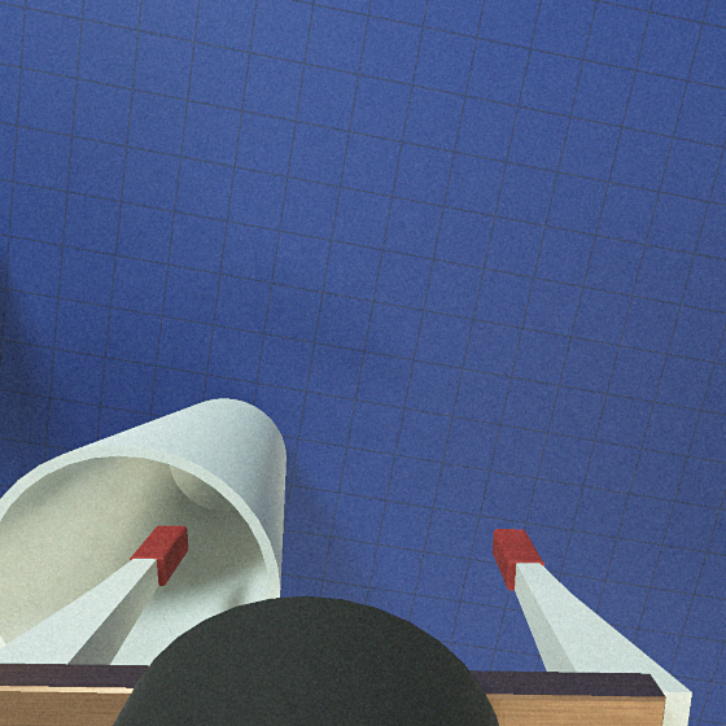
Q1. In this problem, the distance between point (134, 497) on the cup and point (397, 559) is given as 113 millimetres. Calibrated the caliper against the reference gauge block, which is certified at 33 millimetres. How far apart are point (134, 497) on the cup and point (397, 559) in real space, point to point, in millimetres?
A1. It comes to 113 millimetres.

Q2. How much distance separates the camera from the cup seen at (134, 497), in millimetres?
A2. The camera is 185 millimetres from the cup seen at (134, 497).

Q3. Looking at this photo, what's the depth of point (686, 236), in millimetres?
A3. 204 millimetres from the camera.

